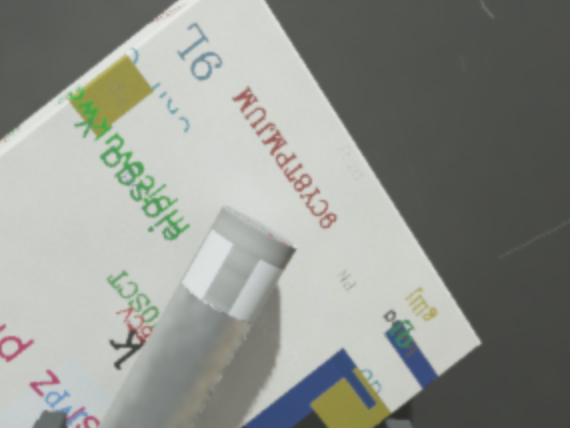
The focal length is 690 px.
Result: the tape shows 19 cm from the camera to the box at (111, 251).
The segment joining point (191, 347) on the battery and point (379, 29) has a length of 13.8 cm.
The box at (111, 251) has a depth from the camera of 19 cm.
